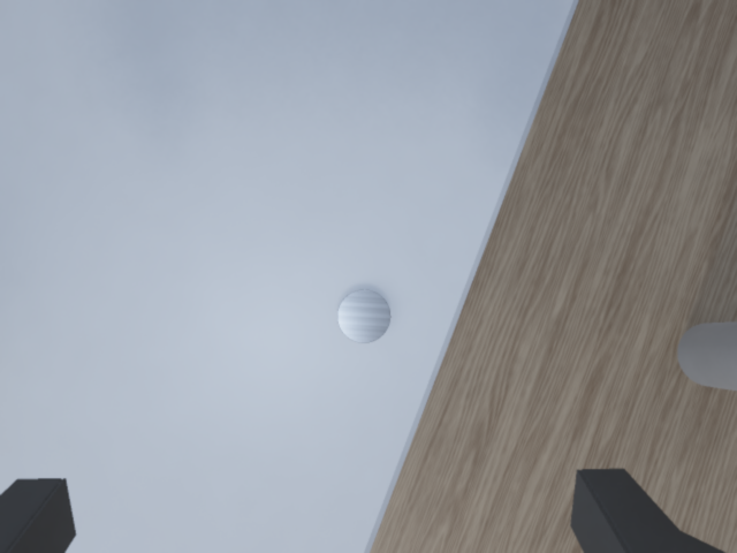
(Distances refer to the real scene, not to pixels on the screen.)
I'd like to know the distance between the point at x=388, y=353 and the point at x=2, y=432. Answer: Approx. 13.7 cm
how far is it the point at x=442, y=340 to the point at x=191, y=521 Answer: Approx. 10.5 cm
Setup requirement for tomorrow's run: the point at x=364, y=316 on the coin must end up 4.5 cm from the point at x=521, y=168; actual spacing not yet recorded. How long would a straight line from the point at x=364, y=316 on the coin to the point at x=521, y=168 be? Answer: Approx. 73.7 cm
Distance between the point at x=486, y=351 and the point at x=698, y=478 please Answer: Approx. 34.1 cm
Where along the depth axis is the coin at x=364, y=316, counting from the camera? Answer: Approx. 20.3 cm
